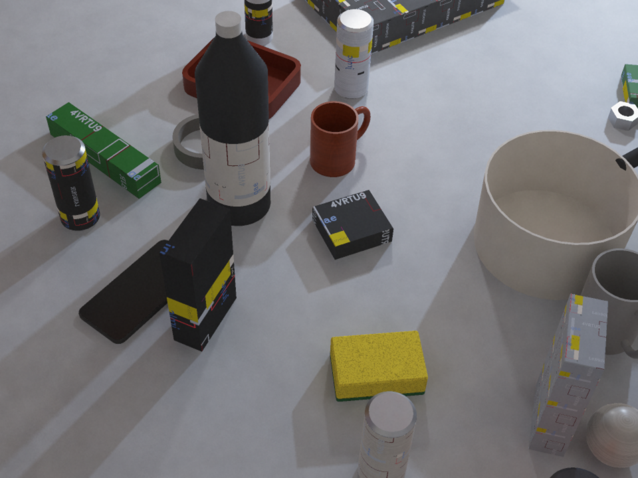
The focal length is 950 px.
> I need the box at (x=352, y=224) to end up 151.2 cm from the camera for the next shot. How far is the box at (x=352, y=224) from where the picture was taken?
126.2 cm.
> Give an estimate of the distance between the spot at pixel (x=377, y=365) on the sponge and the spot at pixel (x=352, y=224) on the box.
22.7 cm.
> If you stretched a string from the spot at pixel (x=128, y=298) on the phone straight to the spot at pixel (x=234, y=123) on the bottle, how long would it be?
26.2 cm.
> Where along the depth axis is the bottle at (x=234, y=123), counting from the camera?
114.8 cm.
